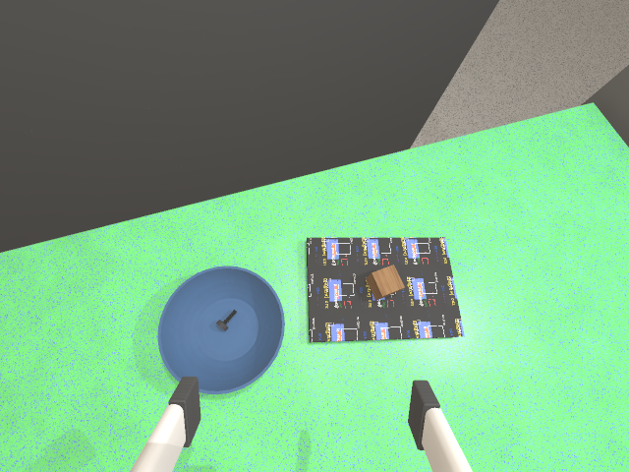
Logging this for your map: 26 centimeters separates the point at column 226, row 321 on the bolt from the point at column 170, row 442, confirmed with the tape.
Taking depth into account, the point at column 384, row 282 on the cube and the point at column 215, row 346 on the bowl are 20.8 centimeters apart.
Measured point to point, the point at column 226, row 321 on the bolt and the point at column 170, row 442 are 26 centimeters apart.
